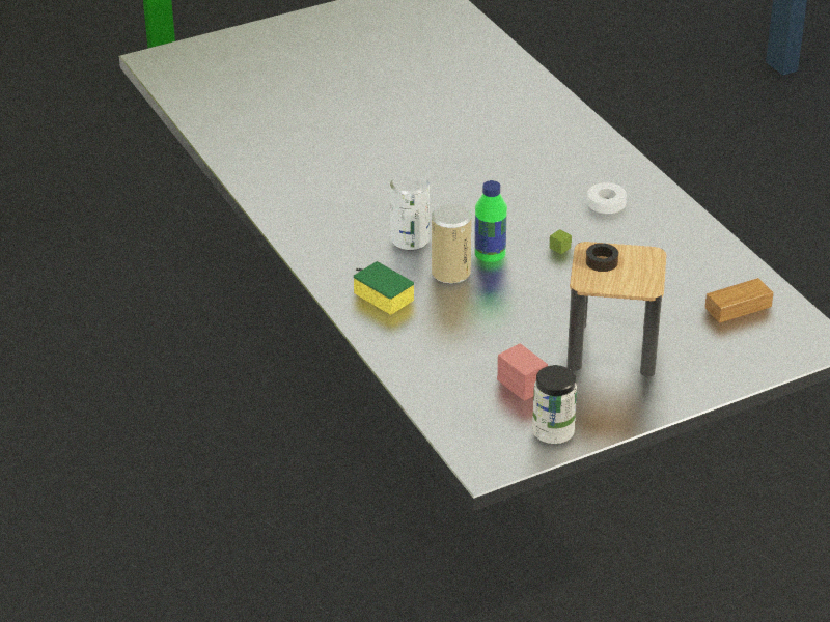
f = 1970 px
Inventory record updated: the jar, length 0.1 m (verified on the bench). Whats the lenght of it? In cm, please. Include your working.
True size ~ 10.0 cm (given)
So the length is 10.0 cm.
